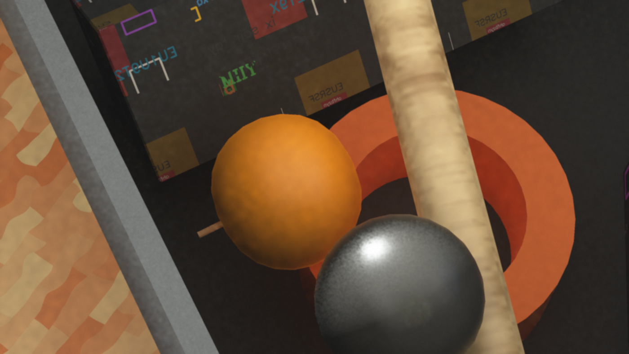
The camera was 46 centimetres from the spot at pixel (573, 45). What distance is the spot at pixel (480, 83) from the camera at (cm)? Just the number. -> 45.4
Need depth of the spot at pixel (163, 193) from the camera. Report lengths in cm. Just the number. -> 43.7
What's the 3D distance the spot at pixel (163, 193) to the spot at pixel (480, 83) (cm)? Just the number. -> 11.5
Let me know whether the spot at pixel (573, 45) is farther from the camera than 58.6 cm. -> No
